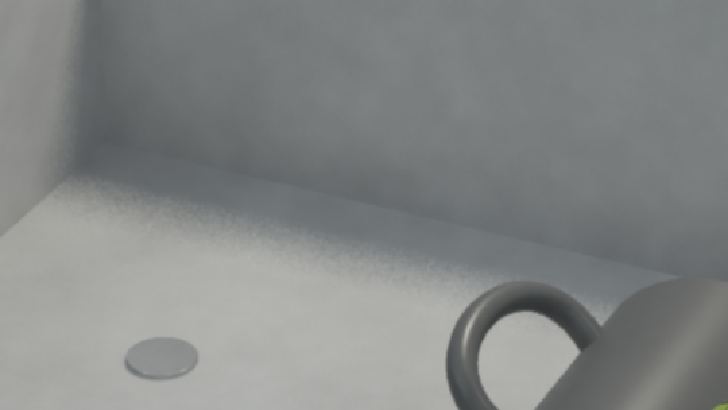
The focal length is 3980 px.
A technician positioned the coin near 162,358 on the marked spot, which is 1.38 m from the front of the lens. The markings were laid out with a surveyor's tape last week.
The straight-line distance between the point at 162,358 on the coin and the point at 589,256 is 0.17 m.
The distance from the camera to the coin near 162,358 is 1.38 m.
